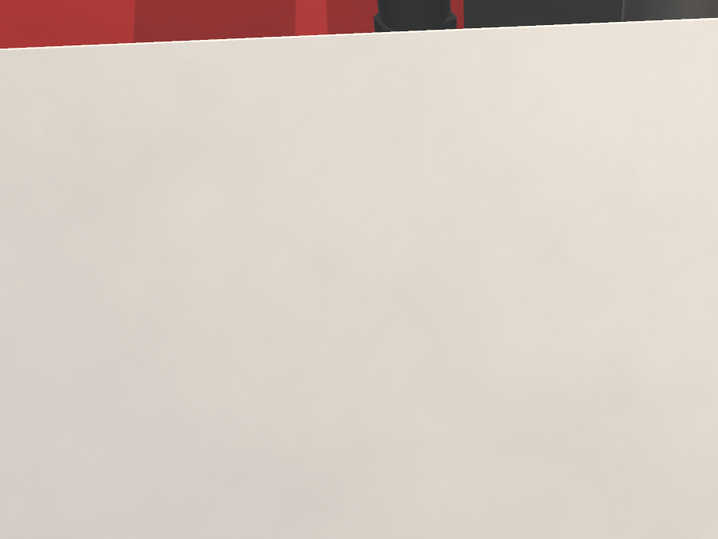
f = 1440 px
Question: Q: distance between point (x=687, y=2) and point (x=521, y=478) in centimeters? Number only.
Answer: 54.3

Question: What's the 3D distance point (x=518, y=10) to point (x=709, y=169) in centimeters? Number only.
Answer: 81.6

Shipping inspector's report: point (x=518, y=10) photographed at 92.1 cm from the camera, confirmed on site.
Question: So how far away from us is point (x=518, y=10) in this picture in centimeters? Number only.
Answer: 92.1

